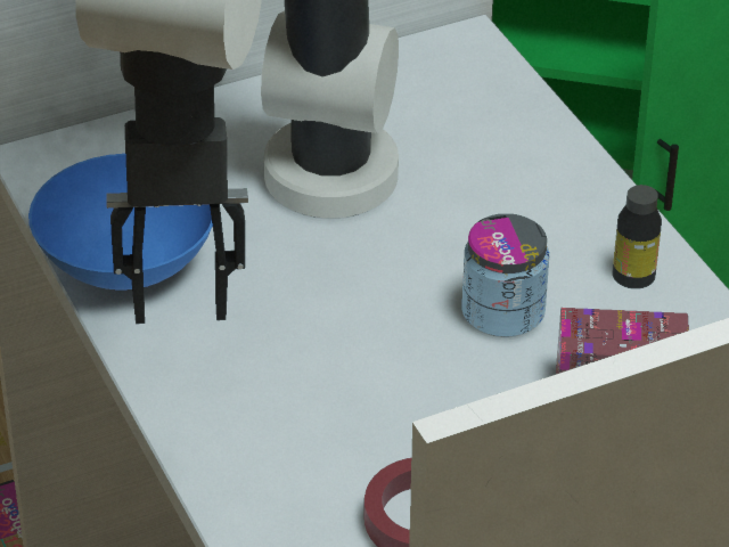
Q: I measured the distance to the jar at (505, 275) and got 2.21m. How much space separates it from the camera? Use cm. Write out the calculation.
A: Distance ≈ 221.0 cm, as given
So the depth is 221.0 cm.
